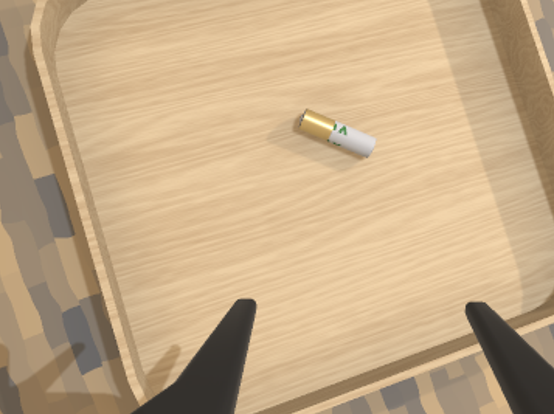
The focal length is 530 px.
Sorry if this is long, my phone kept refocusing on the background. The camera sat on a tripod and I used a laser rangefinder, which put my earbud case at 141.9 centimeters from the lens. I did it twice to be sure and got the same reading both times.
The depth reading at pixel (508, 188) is 37.1 centimeters.
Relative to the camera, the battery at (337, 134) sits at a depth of 34.5 centimeters.
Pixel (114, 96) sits 34.3 centimeters from the camera.
